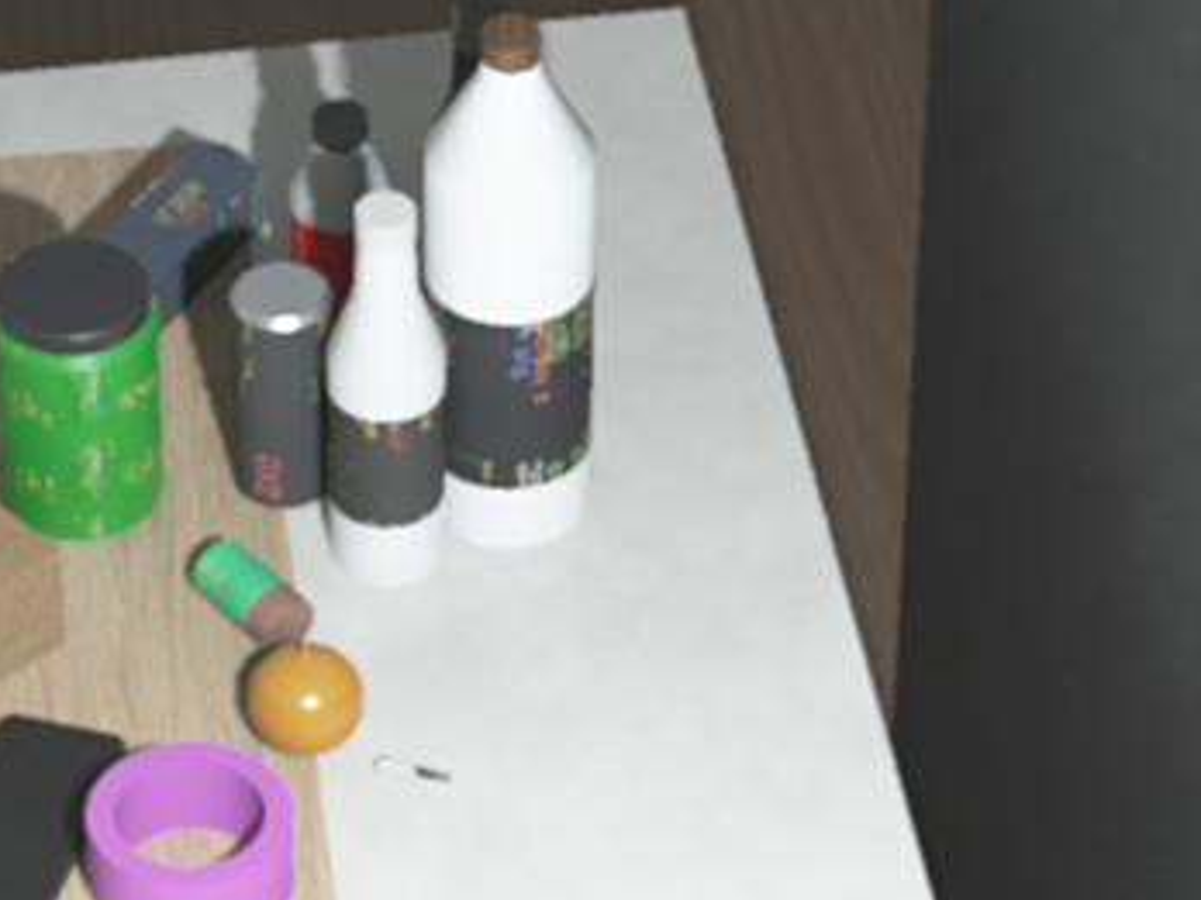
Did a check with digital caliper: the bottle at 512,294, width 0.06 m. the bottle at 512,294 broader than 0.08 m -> No
